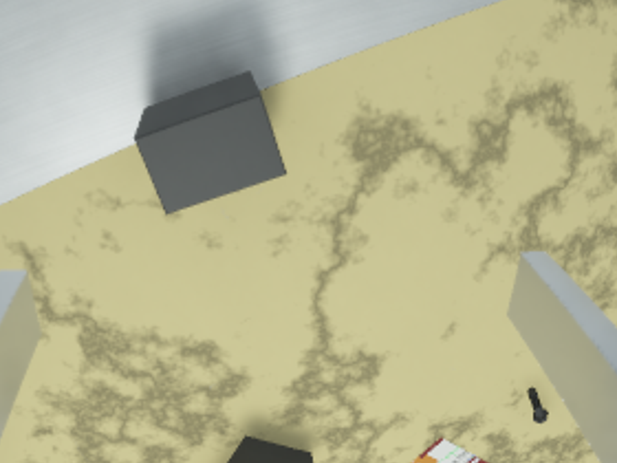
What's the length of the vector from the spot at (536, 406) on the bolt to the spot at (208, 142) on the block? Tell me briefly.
That's roughly 11 inches.

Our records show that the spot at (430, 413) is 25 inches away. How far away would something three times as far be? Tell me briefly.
That comes to 75 inches.

